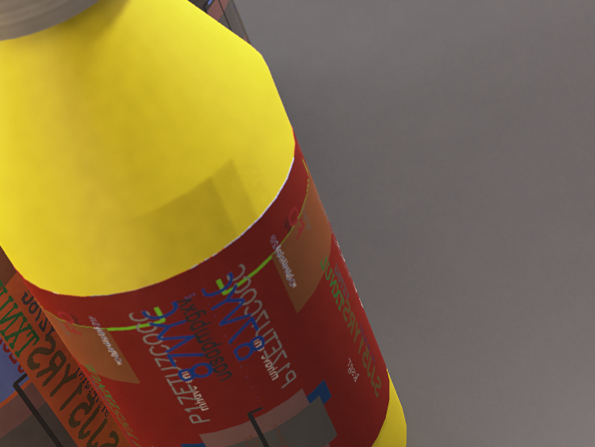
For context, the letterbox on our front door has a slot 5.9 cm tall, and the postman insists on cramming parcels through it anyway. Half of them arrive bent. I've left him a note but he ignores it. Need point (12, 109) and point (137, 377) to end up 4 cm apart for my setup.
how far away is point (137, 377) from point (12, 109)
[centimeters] Roughly 5.3 cm.
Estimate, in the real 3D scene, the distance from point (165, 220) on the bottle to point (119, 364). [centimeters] 3.4 cm or so.
